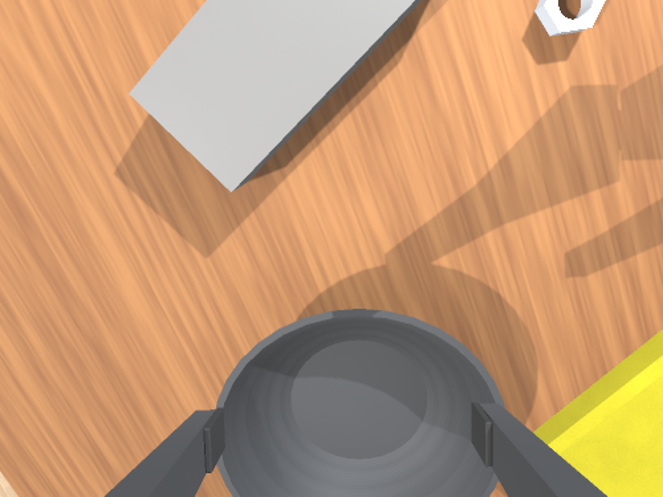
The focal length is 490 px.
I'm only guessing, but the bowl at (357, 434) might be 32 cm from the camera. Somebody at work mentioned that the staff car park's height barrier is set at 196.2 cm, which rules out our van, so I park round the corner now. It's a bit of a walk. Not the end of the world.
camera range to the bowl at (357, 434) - 23.5 cm.
